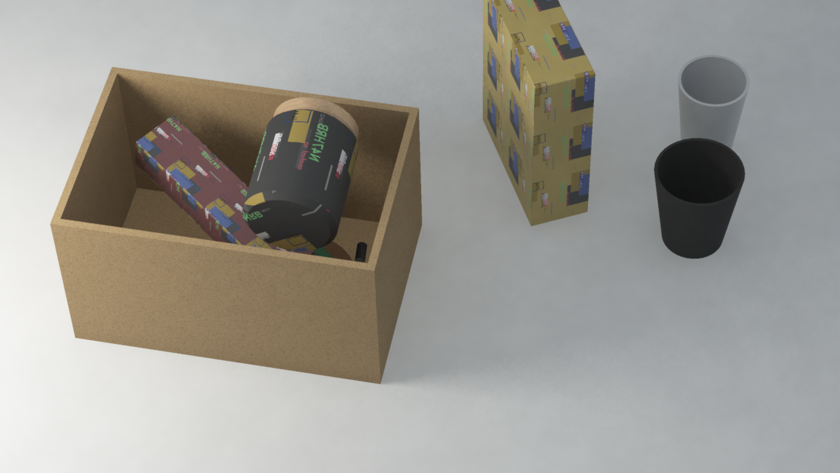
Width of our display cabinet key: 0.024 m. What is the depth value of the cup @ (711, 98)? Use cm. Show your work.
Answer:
Real span ≈ 6.4 cm
Edge pixels: (678, 93), (743, 105)
Span in the image = √((743 - 678)² + (105 - 93)²) = 66 px
Focal length ≈ 2310 px
Distance from the camera = focal length × real span / span in the image = 2310 × 6.4 / 66 = 224.0 cm
